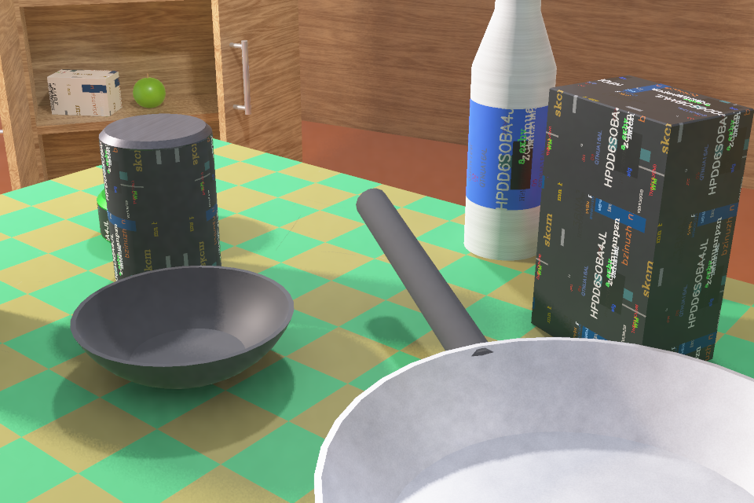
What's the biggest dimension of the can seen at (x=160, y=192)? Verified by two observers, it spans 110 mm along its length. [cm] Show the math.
True size = 11.0 cm (as stated)
Answer: 11.0 cm
